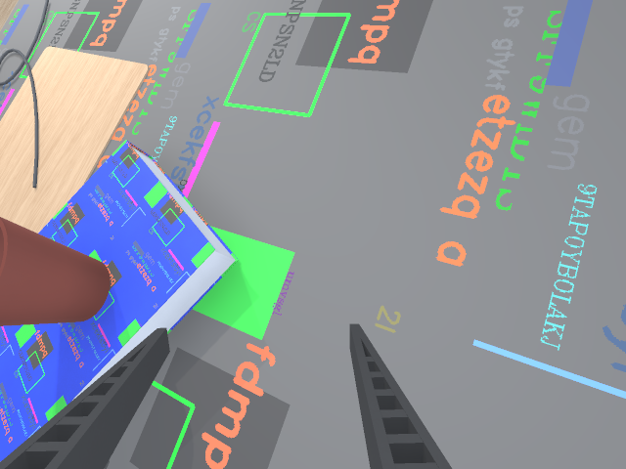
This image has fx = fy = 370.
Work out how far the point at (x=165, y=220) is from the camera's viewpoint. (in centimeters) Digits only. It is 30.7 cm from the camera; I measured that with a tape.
30.7
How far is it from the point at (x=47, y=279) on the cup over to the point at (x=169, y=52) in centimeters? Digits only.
30.1
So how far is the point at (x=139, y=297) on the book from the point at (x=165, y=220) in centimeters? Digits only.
6.5
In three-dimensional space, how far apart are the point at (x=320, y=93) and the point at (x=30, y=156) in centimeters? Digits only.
37.4
